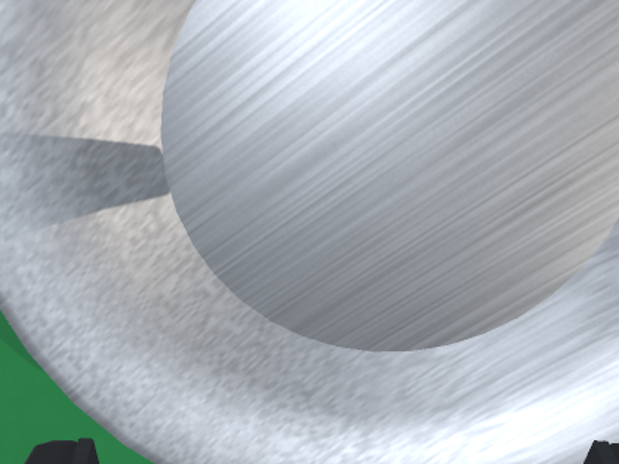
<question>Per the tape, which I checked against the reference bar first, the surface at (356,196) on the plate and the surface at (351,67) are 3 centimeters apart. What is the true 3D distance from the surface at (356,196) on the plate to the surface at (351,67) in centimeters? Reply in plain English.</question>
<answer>It comes to 3 cm.</answer>
